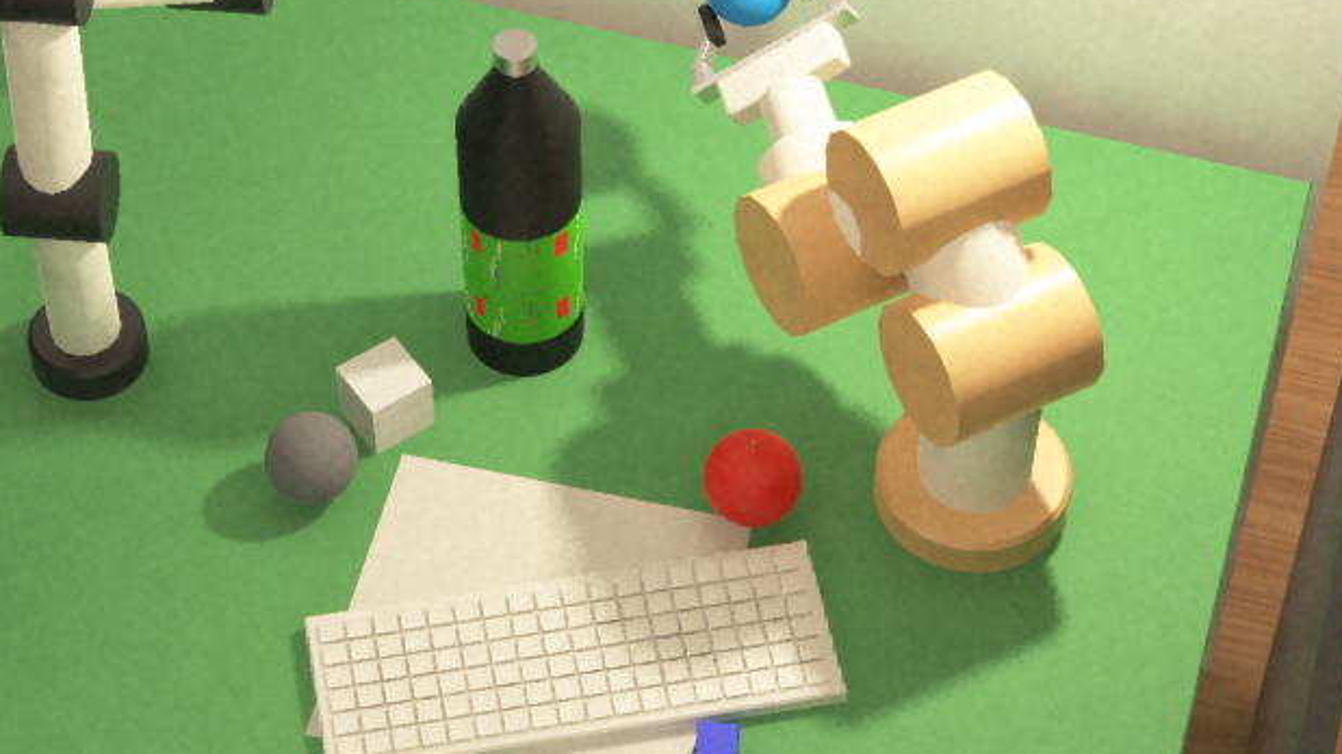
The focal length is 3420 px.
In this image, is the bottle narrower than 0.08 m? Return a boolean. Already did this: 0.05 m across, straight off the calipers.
True
